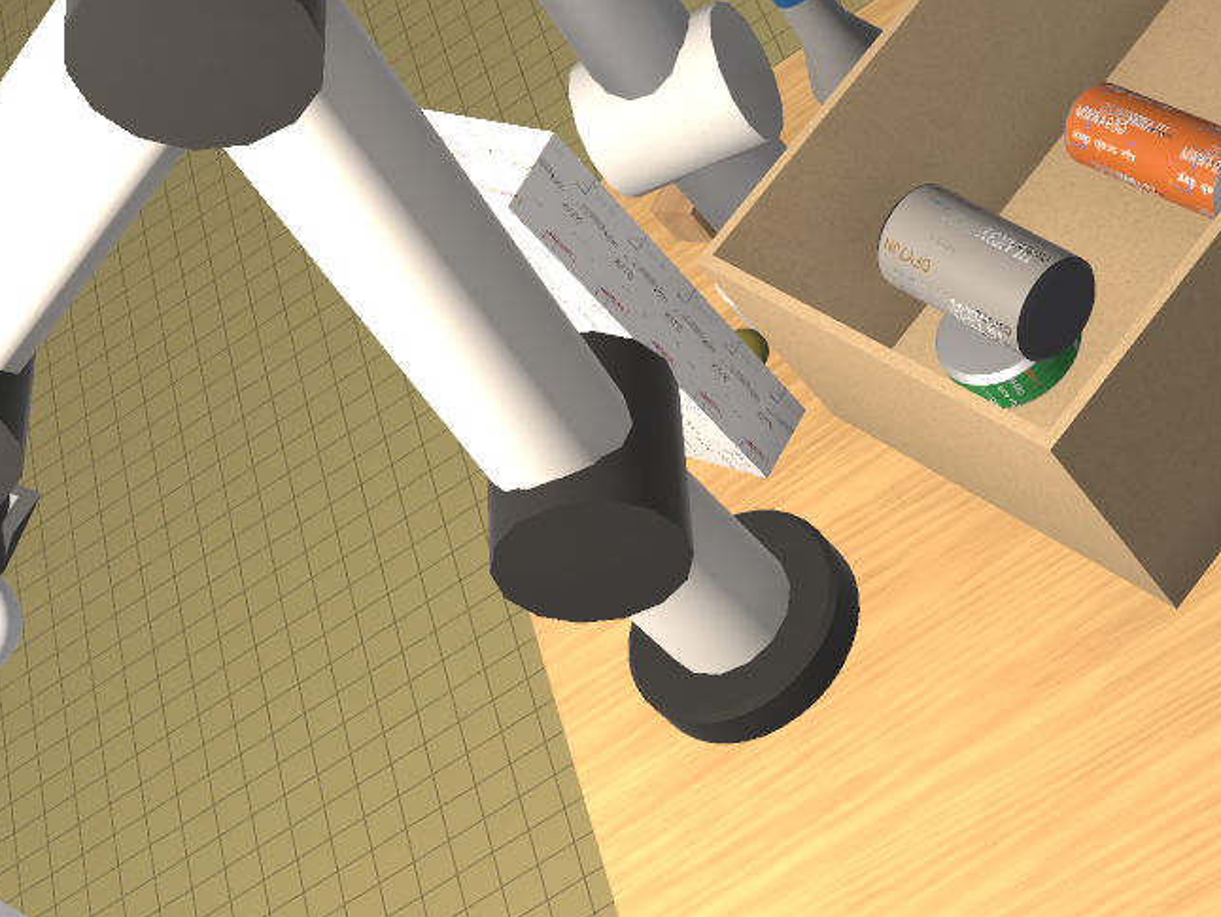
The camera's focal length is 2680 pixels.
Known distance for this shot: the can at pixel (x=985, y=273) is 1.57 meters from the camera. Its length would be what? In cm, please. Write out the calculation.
Distance = 157.0 cm (given)
Endpoints: (885, 221), (1086, 324)
Span in the image = sqrt((1086 - 885)**2 + (324 - 221)**2) = 226 px
True span = distance * span in the image / focal length = 157.0 * 226 / 2680 = 13.2 cm
